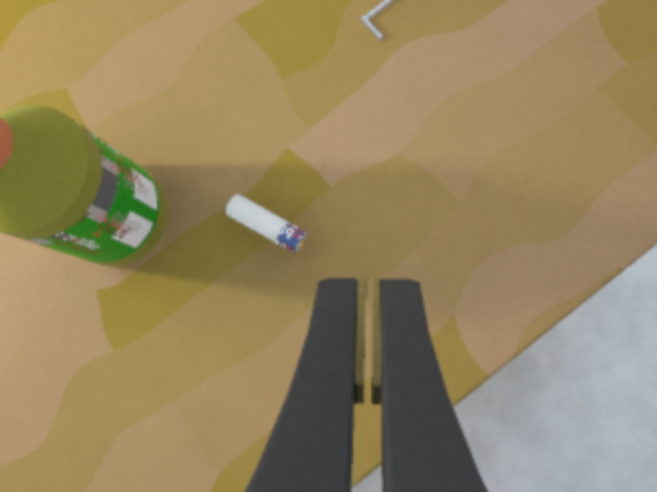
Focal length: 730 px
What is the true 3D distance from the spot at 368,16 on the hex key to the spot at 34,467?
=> roughly 33.9 cm
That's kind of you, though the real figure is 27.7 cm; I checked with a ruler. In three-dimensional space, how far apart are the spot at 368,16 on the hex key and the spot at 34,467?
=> According to the information above, 27.7 cm.
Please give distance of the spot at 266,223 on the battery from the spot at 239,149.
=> It comes to 4.7 cm.
